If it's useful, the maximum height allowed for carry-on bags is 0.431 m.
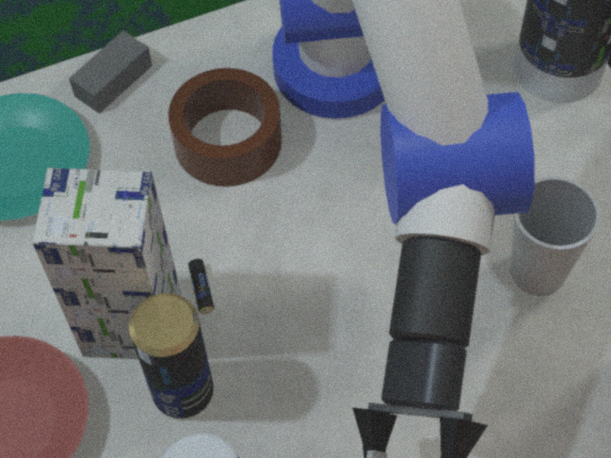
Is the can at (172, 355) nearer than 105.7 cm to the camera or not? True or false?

true

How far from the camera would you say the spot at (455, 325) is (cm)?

85.5

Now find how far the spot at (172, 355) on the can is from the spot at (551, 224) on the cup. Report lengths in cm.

36.3

